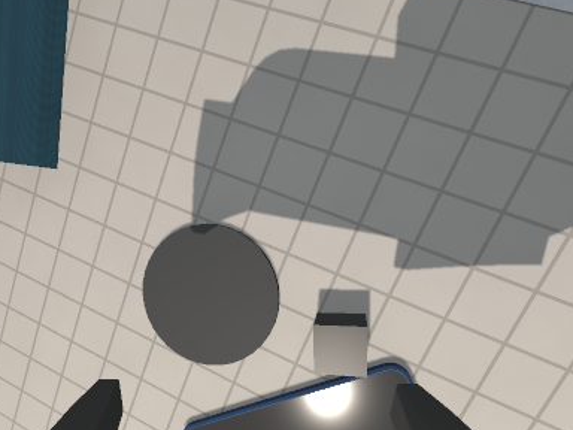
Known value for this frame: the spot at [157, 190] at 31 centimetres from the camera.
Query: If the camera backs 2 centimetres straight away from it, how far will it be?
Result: 33 centimetres
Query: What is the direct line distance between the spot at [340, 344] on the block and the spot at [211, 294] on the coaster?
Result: 10.3 centimetres
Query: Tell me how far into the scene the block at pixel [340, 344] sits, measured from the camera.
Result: 25.8 centimetres
